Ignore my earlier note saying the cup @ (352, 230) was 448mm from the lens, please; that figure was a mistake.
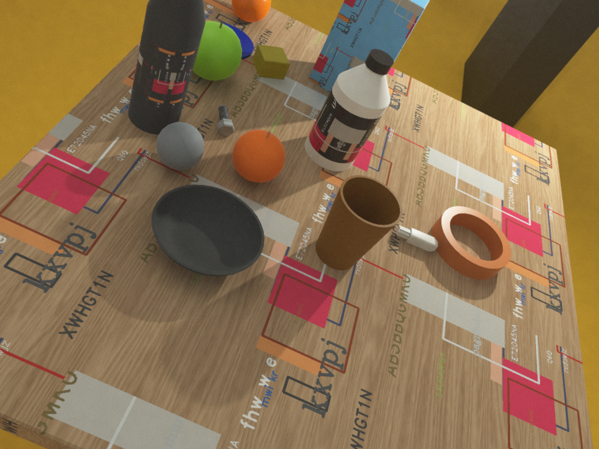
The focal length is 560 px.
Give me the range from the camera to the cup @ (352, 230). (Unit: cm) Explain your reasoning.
Actual size ≈ 10.5 cm
Endpoints: (317, 255), (386, 186)
Size in pixels = √((386 − 317)² + (255 − 186)²) = 98 px
Distance from the camera = focal length × actual size / size in pixels = 560 × 10.5 / 98 = 60.0 cm
